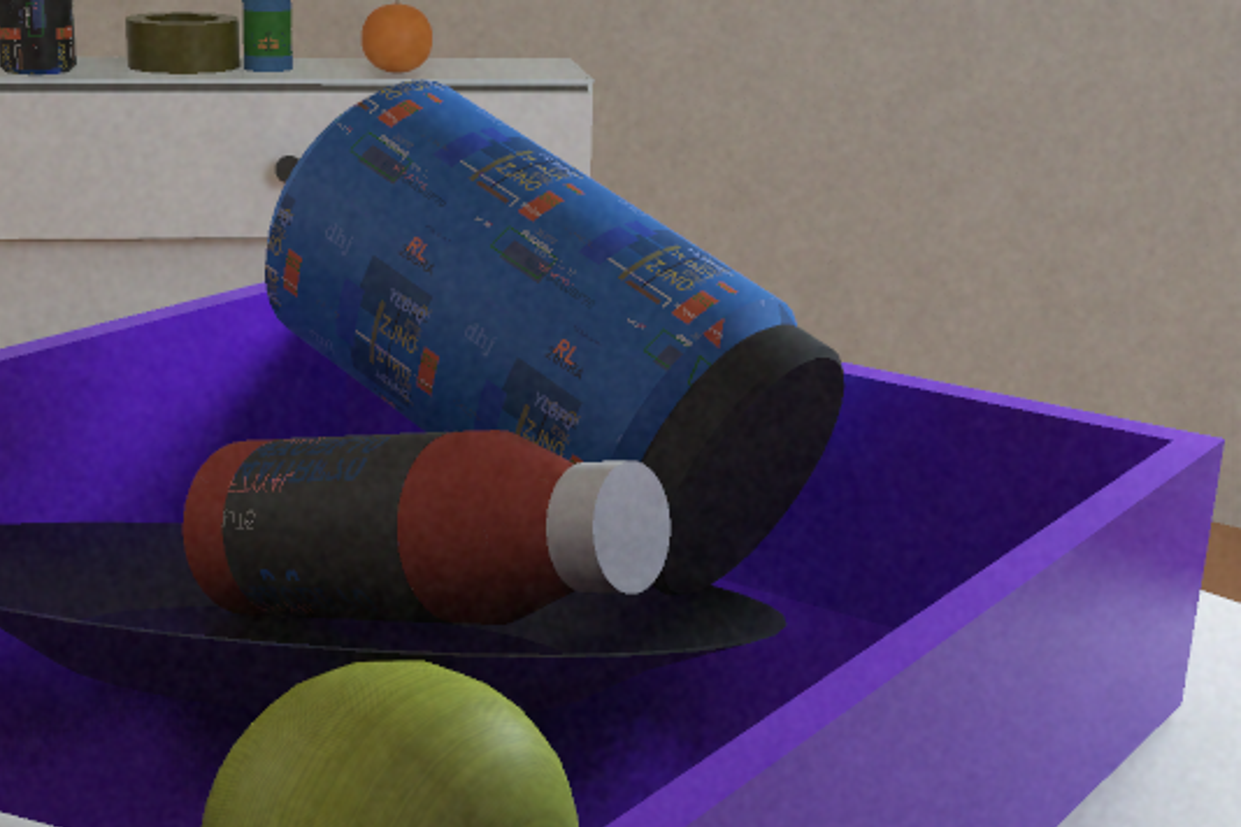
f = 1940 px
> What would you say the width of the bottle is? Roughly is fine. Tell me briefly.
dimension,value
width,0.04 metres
In reality, the bottle is 0.04 metres wide.
